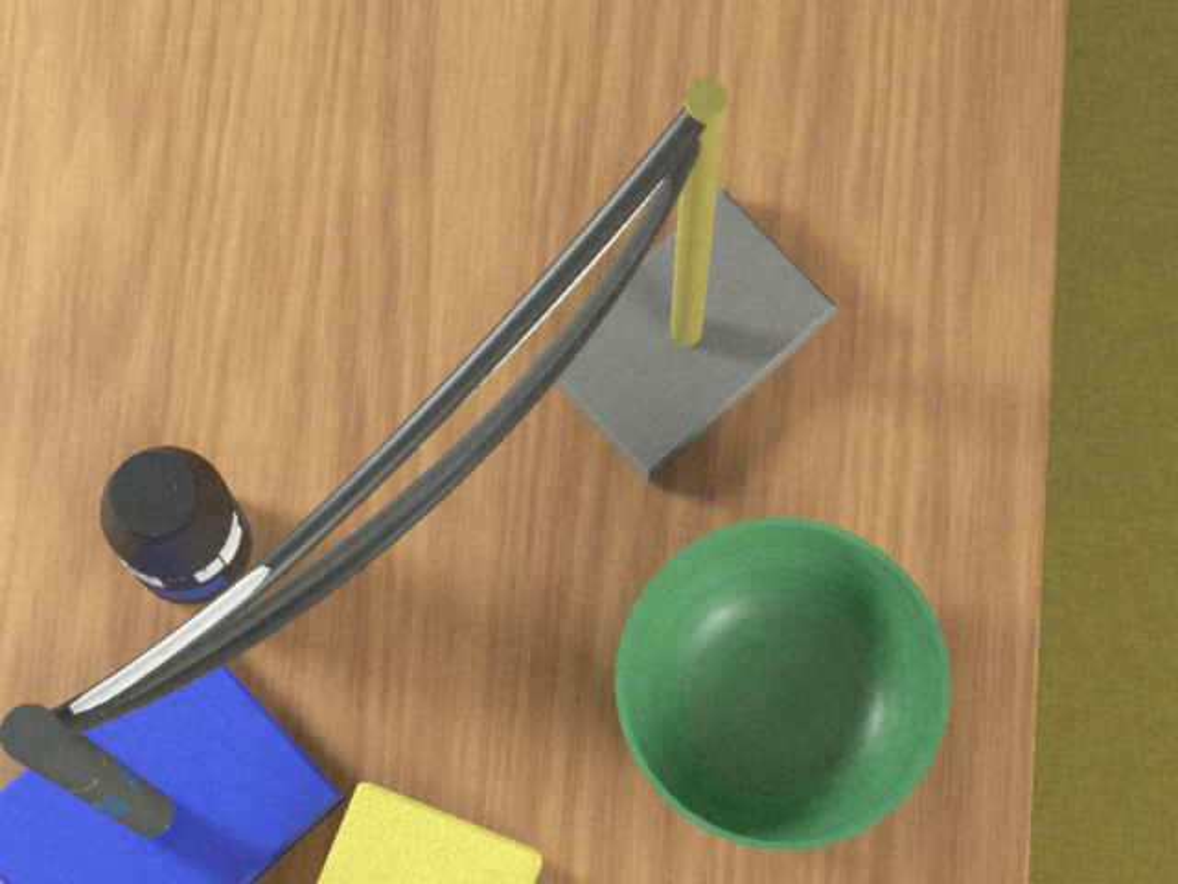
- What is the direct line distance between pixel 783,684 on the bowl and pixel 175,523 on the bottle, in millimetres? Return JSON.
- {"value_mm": 239}
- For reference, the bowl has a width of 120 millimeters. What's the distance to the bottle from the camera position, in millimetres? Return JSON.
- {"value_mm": 1103}
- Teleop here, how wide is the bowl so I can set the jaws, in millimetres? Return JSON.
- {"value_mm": 120}
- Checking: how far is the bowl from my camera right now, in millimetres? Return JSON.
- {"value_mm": 1187}
